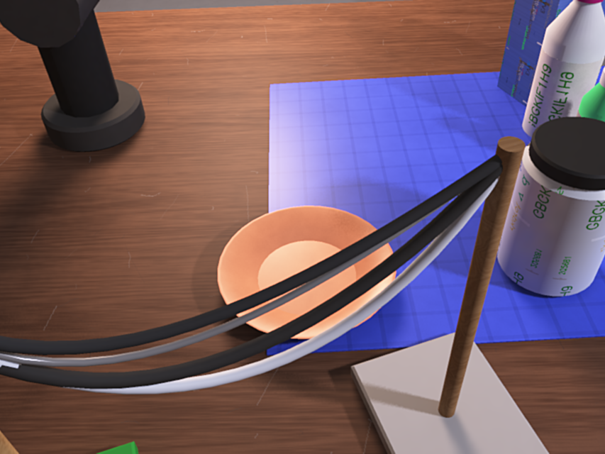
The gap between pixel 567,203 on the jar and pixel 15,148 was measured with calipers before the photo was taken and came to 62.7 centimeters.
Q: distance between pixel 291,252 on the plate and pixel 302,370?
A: around 12.9 centimeters
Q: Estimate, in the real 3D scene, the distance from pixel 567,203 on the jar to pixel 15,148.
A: 62.7 centimeters
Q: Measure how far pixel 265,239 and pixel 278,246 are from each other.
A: around 1.4 centimeters
